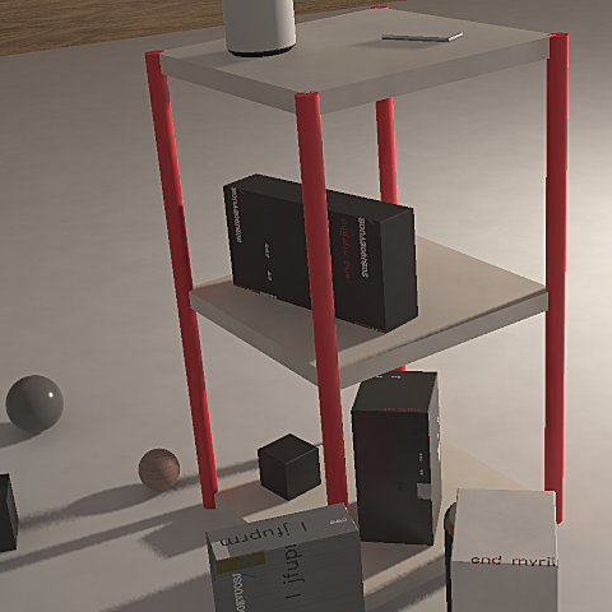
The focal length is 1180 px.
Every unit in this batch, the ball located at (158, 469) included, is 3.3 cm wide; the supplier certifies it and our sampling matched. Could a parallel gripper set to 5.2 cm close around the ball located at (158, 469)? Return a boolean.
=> True
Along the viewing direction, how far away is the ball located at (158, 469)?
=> About 95.4 cm
